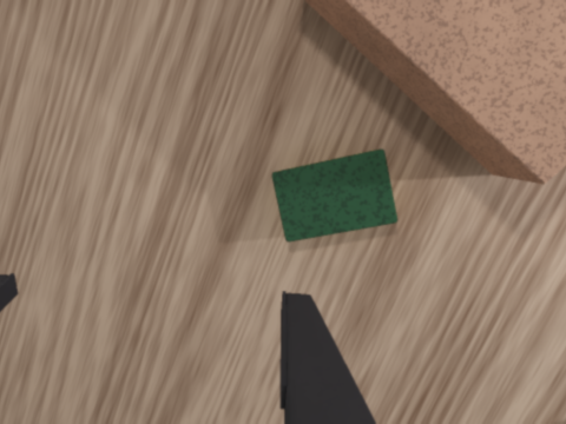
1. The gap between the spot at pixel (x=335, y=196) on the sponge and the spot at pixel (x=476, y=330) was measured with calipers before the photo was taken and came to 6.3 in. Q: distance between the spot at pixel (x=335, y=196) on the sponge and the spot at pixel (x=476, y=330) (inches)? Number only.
6.3
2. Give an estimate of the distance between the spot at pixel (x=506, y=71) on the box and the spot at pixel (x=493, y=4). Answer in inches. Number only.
1.4
